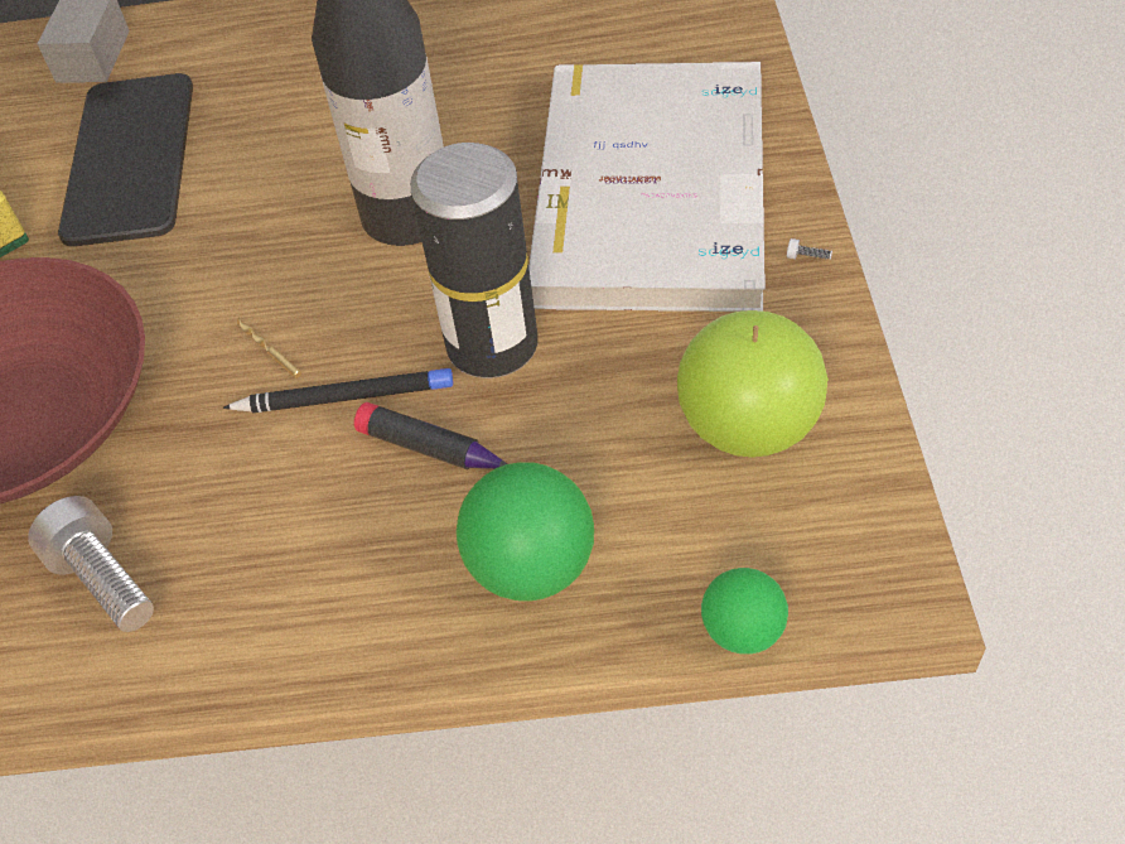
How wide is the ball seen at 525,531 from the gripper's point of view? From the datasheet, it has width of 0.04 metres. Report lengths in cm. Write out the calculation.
Actual size ≈ 4.0 cm, as given
No estimate is needed, so the answer is 4.0 cm.
